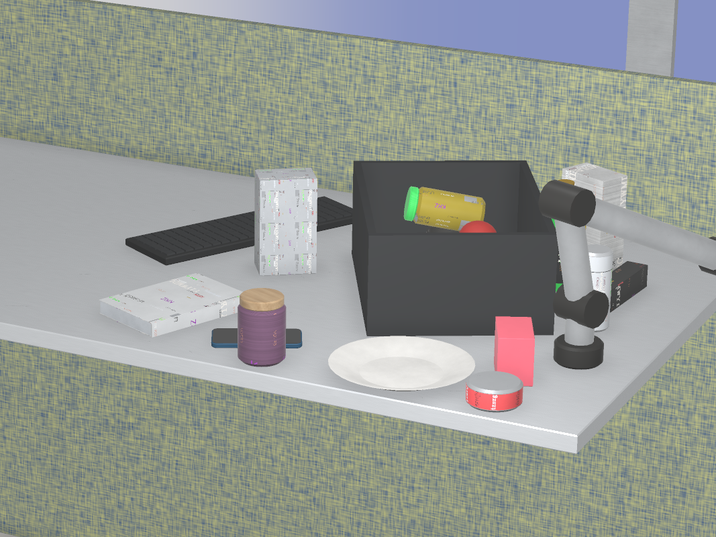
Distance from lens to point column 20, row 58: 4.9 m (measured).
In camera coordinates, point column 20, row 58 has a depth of 4.9 m.
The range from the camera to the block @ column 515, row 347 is 3.76 m.
